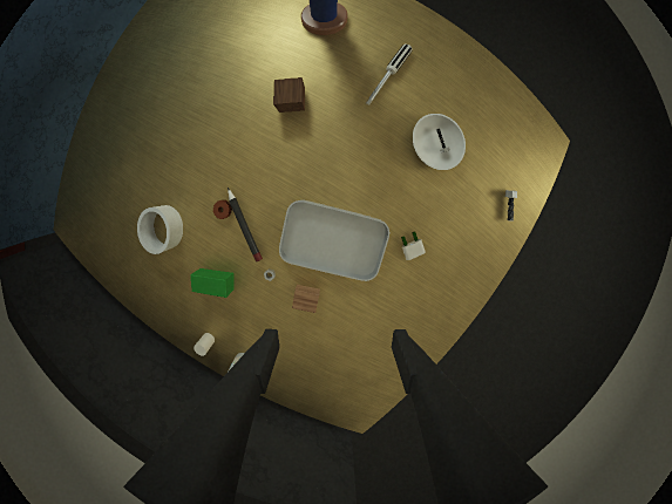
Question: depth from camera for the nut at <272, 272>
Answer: 44.4 cm, roughly.

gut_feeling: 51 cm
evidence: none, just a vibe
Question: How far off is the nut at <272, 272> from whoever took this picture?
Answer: Estimated at 44.4 cm.

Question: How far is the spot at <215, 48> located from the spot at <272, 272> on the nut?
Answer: About 48.4 cm.

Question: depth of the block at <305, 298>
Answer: It's roughly 43.8 cm from the lens.

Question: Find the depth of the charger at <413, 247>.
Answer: Estimated at 43.2 cm.

